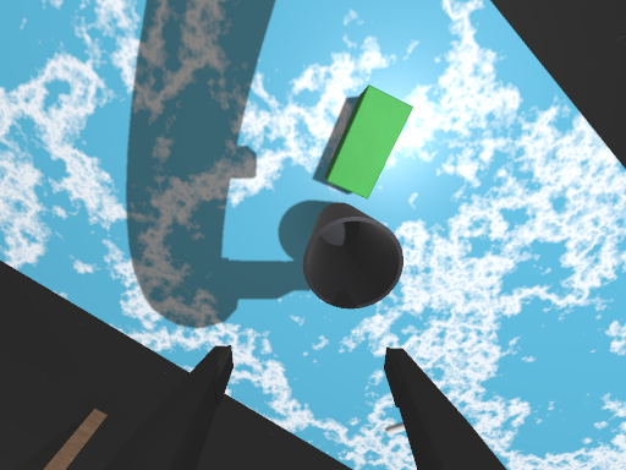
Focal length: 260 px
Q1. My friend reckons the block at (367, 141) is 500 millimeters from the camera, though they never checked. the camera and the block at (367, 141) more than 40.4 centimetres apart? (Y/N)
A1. N.

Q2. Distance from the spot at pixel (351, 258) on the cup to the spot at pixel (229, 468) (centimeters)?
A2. About 185.4 centimetres.

